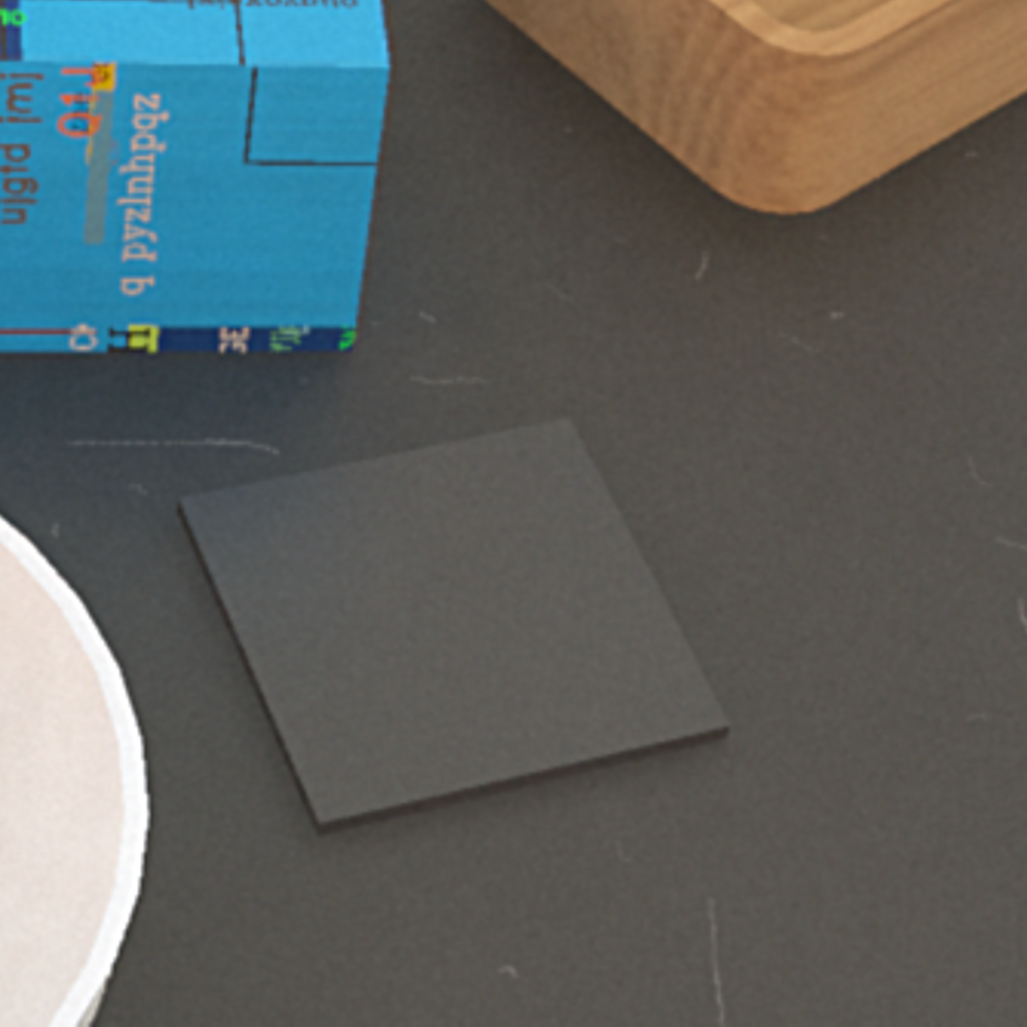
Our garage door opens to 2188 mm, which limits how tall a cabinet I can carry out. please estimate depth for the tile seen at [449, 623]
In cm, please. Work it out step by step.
Actual size ≈ 7.4 cm
Endpoints: (246, 667), (649, 571)
Size in pixels = √((649 - 246)² + (667 - 571)²) = 414 px
Focal length ≈ 4280 px
Distance = focal length · actual size / size in pixels = 4280 · 7.4 / 414 = 76.5 cm
